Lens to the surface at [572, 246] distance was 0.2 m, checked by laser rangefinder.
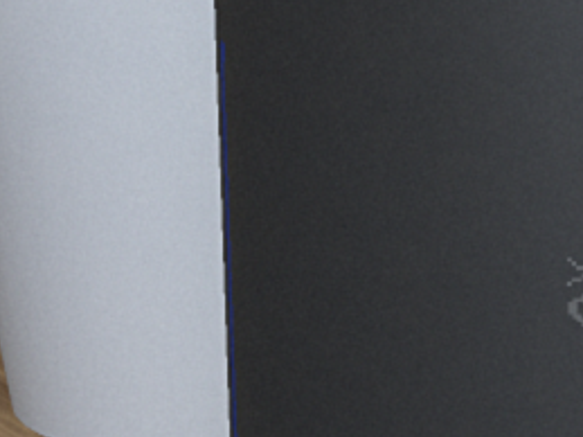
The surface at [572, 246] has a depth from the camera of 0.2 m.
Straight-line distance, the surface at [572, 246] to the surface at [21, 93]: 0.264 m.
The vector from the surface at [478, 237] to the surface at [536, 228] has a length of 0.004 m.
